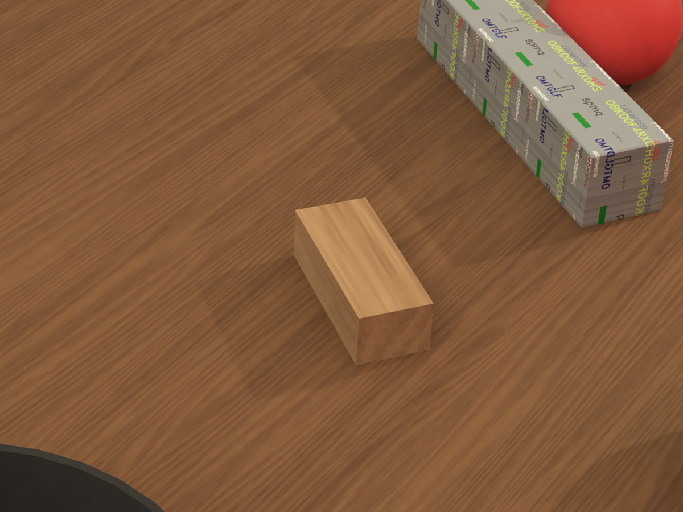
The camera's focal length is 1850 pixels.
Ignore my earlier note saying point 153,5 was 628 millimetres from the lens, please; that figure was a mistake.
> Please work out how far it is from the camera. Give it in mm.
around 1001 millimetres
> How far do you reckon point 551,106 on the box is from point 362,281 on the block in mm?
around 148 millimetres
